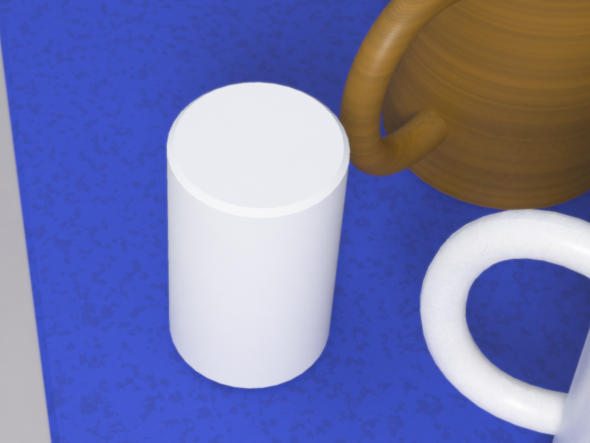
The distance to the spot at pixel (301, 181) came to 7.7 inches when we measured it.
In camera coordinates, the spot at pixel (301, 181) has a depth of 7.7 inches.
